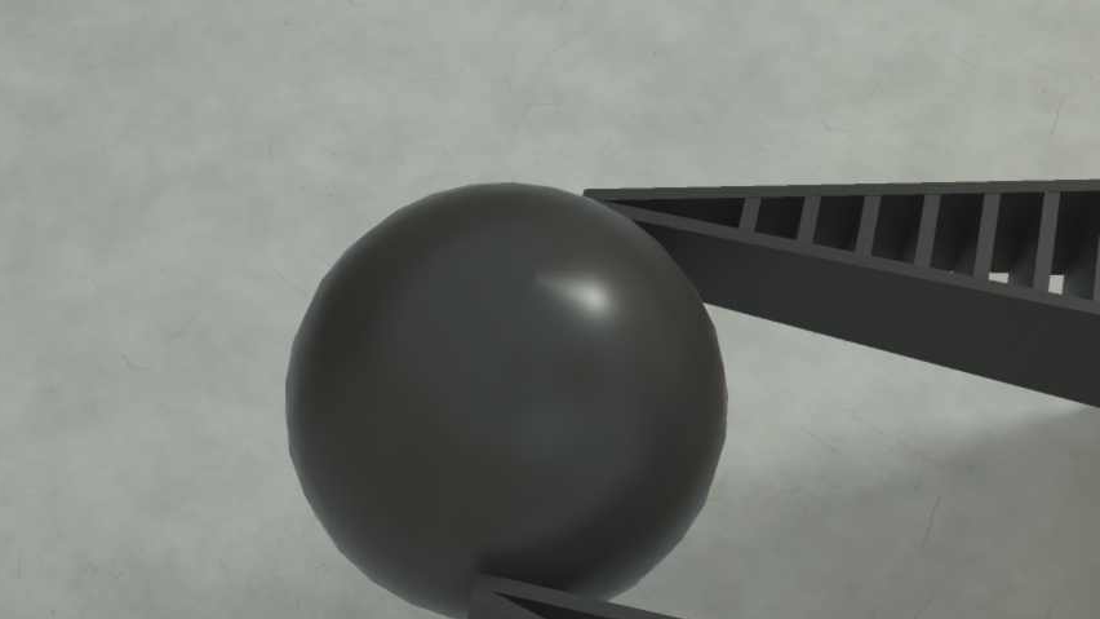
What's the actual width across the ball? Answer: 6.4 centimetres
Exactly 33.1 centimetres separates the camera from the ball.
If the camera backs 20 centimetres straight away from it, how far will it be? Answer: 53.1 centimetres
